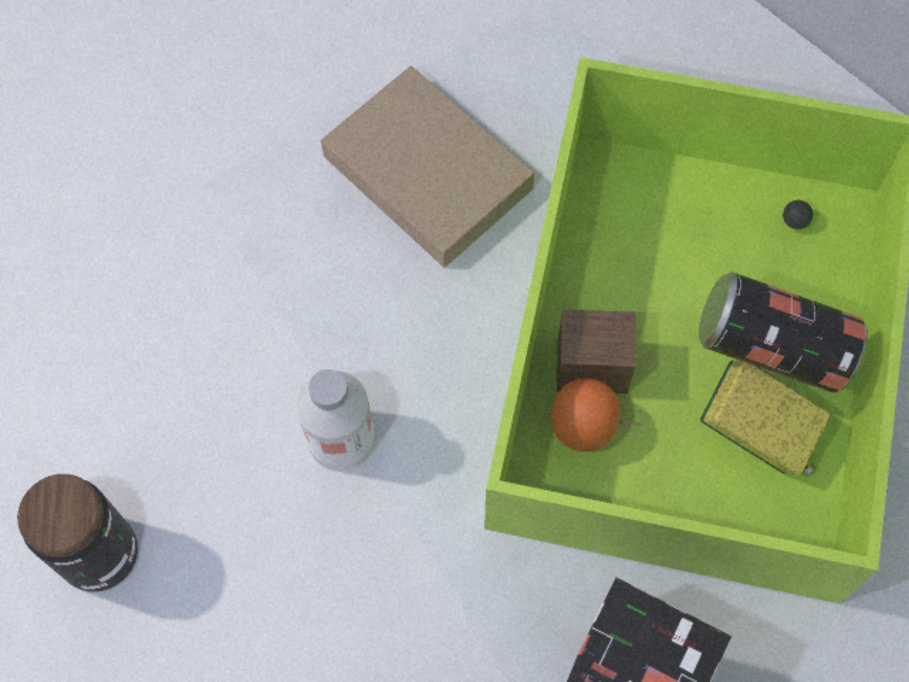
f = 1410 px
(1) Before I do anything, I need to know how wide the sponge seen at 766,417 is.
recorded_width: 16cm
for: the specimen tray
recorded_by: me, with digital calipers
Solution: 6.4cm
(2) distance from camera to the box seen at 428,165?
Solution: 129cm
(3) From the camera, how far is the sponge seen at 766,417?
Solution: 116.5cm
